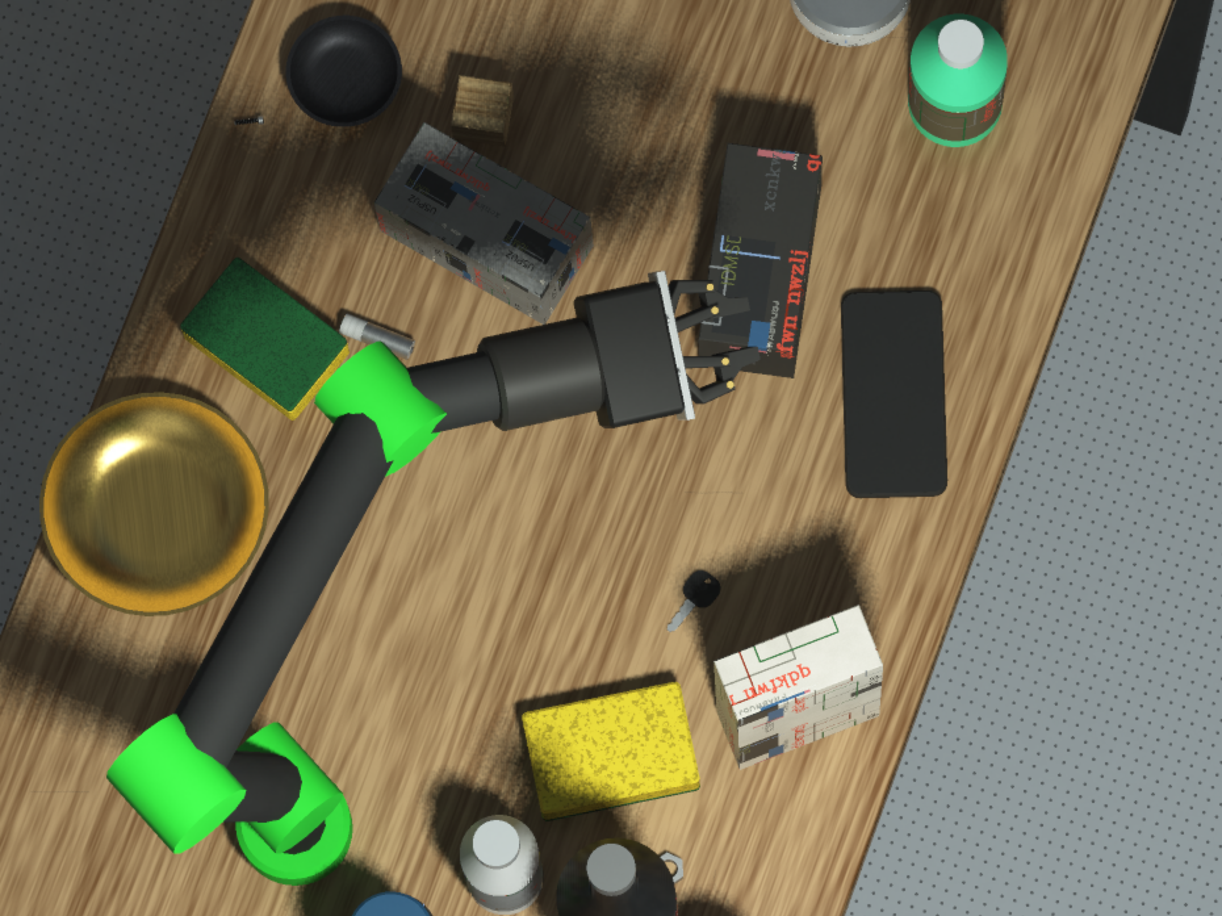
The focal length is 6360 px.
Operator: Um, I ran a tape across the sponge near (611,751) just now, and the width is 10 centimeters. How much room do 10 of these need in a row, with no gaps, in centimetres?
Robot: 100
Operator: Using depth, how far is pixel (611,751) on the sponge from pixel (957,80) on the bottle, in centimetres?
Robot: 68
